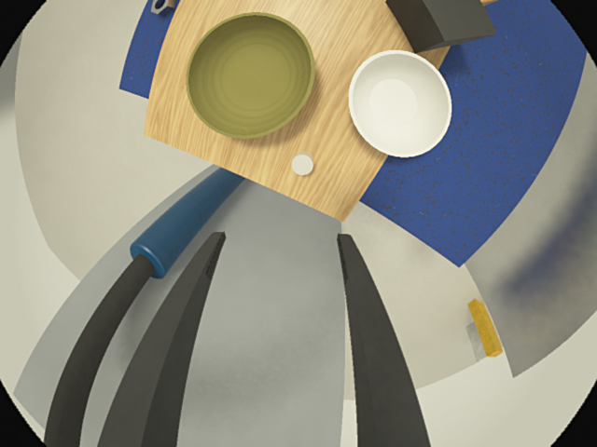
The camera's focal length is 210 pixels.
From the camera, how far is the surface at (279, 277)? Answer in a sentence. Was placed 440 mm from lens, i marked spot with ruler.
In camera coordinates, the surface at (279, 277) has a depth of 440 mm.
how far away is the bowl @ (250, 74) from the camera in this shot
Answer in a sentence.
The camera is separated from the bowl @ (250, 74) by 134 mm.
